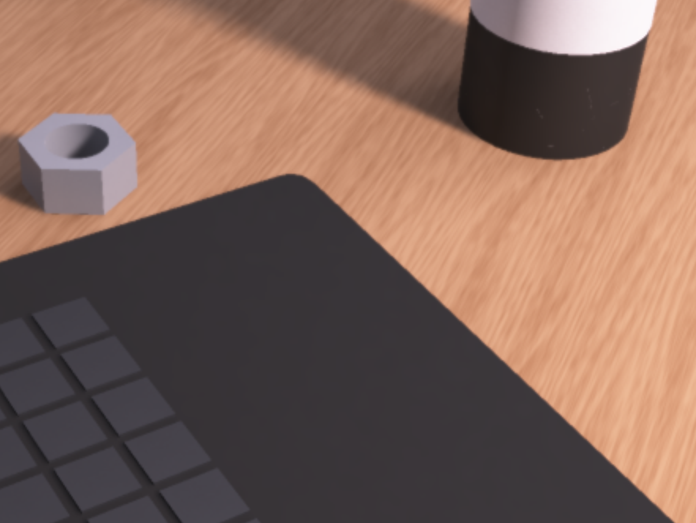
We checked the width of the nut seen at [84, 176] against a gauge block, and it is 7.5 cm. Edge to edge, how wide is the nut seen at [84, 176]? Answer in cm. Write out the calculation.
Real size = 7.5 cm (given)
Answer: 7.5 cm
